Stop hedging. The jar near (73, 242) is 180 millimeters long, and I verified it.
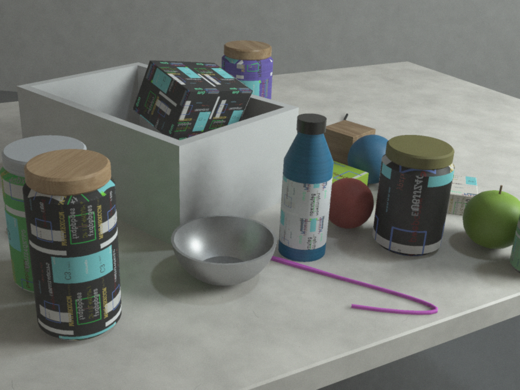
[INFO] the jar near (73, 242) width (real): 78 millimeters
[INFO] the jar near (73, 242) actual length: 180 millimeters
